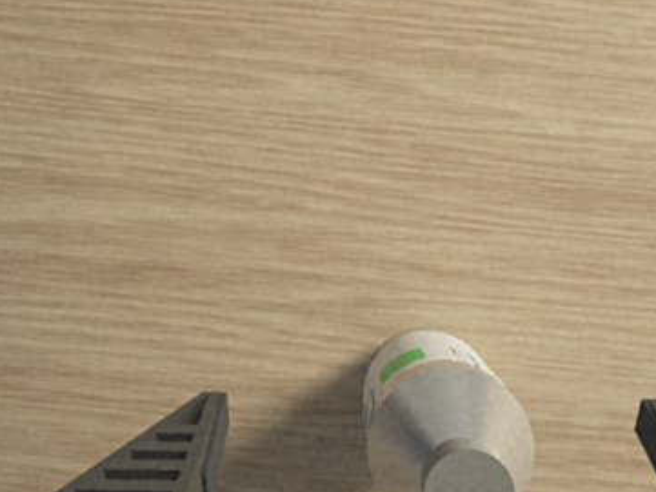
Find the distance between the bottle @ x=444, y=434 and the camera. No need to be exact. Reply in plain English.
It's roughly 0.26 m from the lens.
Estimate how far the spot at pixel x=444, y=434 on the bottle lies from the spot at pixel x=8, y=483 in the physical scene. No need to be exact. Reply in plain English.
I get 0.26 m.
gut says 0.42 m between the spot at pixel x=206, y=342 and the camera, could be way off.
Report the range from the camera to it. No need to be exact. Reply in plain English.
It's about 0.39 m away.
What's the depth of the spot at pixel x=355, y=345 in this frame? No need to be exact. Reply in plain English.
0.38 m.
